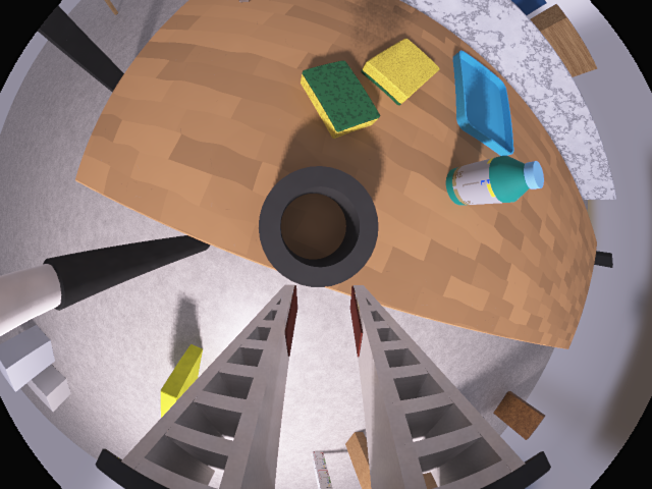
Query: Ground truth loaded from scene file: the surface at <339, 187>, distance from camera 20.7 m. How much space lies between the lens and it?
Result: About 20.7 cm, going by the photo. Is 20.7 m a typo?
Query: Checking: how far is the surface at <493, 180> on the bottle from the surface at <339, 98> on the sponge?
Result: 20.1 cm
